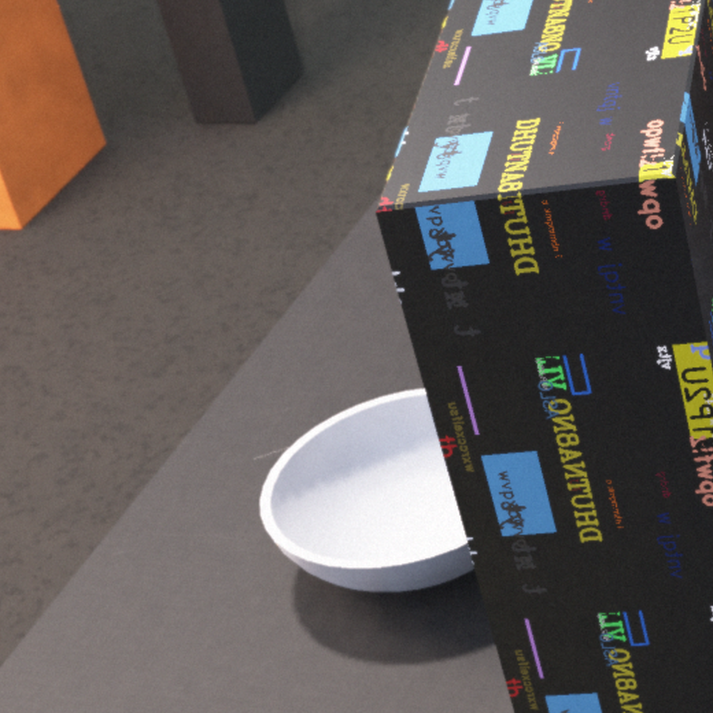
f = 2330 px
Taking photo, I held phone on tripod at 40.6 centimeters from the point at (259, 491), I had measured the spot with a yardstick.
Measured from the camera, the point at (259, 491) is 40.6 centimeters away.
